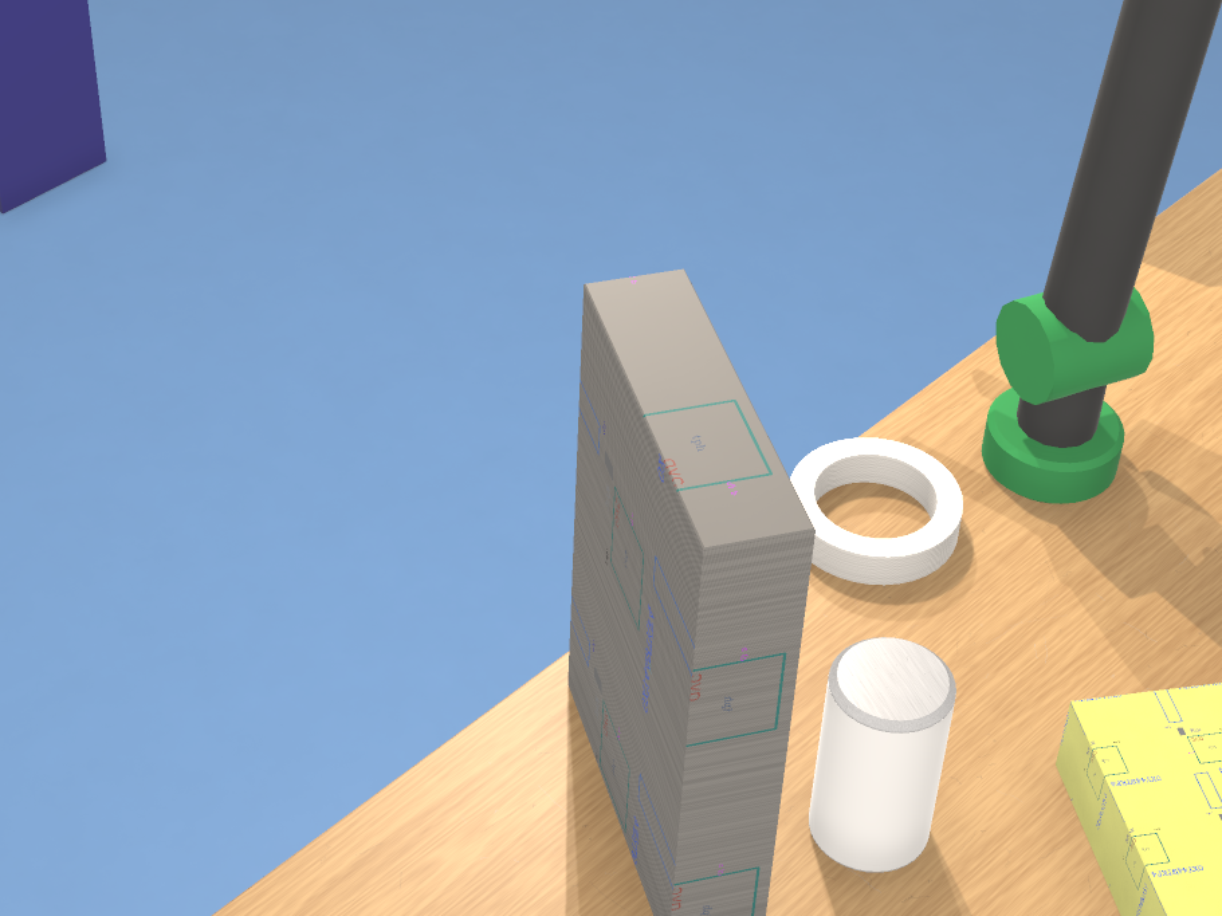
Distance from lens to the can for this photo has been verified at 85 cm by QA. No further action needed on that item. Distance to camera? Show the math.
Distance = 85.0 cm (your figure)
Answer: 85.0 cm
